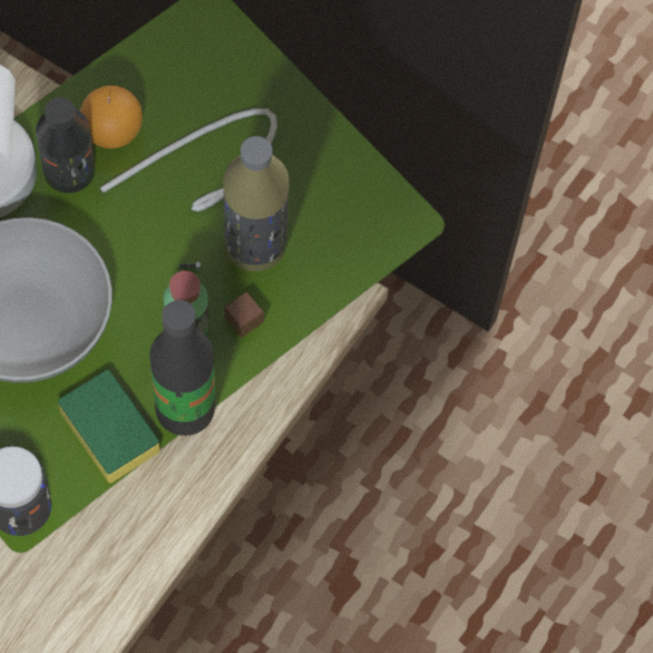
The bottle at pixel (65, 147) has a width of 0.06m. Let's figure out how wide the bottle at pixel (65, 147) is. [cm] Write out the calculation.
Physical size = 6.0 cm (your figure)
No estimate is needed, so the answer is 6.0 cm.
